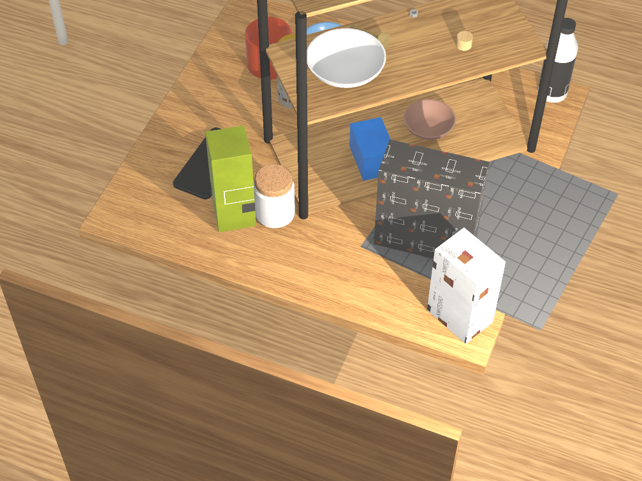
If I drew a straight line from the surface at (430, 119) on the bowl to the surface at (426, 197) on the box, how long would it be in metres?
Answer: 0.34
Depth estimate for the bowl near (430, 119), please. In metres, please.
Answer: 2.29
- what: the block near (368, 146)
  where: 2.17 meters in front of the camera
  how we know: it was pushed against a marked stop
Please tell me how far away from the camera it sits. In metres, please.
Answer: 2.17
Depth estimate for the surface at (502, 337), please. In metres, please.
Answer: 2.88
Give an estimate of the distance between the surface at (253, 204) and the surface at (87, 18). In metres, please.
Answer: 1.64
